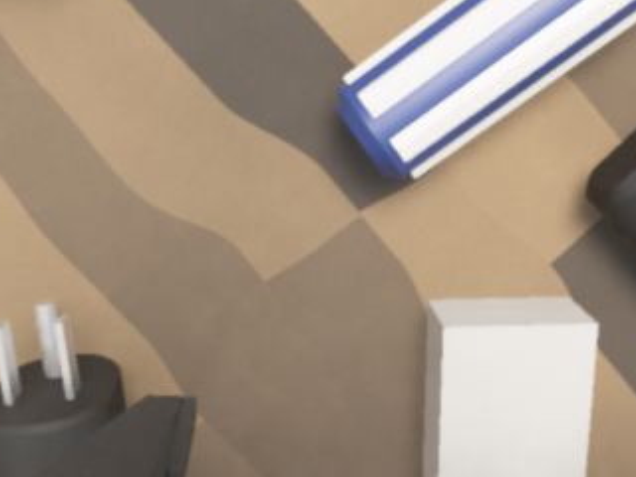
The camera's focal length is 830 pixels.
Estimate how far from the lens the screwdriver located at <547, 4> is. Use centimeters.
15.9
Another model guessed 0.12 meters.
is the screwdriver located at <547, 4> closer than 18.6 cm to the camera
Yes
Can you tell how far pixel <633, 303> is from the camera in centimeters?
20.2
